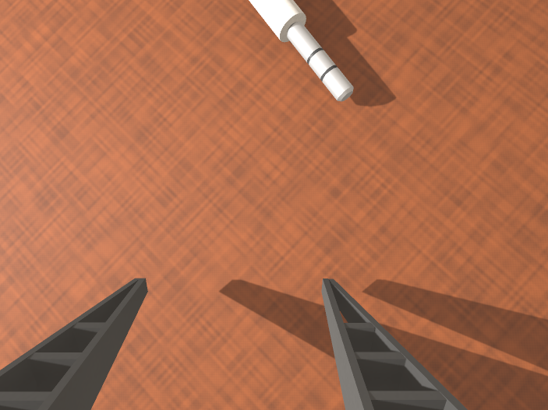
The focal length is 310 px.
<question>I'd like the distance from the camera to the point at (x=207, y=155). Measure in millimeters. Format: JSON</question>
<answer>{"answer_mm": 107}</answer>
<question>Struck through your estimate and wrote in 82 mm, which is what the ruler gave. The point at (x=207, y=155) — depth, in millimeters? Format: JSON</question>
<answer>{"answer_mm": 82}</answer>
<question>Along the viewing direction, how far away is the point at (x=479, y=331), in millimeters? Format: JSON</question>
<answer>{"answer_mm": 72}</answer>
